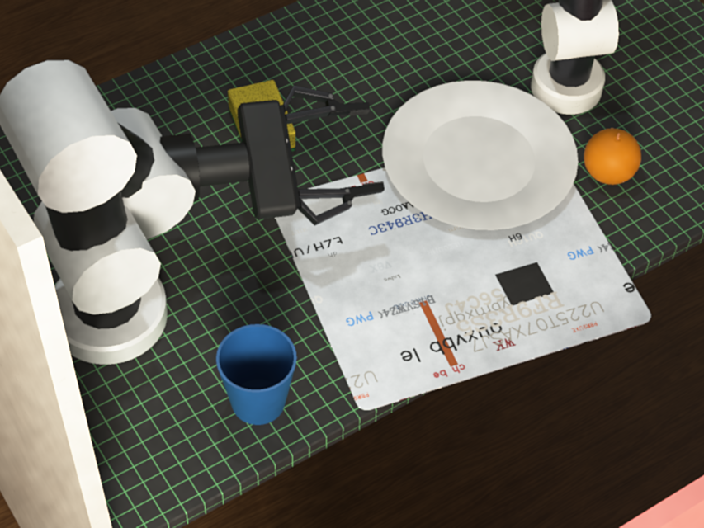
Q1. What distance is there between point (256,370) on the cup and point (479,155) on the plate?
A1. Roughly 1.4 ft.

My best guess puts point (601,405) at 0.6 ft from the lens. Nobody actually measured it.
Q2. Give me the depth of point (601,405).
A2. 8.3 ft.

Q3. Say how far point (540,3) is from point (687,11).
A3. Estimated: 0.7 ft.

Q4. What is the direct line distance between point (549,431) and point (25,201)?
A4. Roughly 3.6 ft in a straight line.

